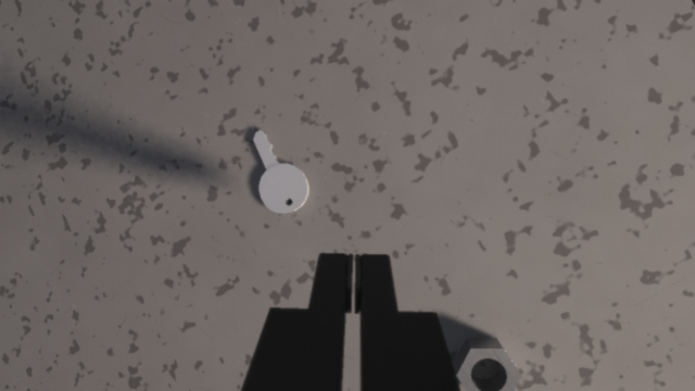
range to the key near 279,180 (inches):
8.1
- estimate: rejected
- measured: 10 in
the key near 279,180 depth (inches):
10
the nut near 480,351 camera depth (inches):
8.8
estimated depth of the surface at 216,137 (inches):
10.4
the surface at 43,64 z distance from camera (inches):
11.2
